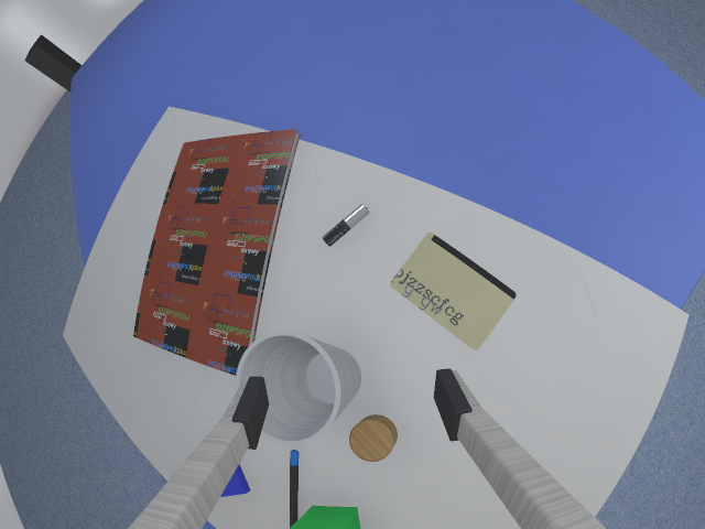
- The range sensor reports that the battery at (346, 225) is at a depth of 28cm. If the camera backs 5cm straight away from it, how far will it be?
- 33cm
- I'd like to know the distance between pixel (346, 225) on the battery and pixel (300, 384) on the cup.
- 13.6cm
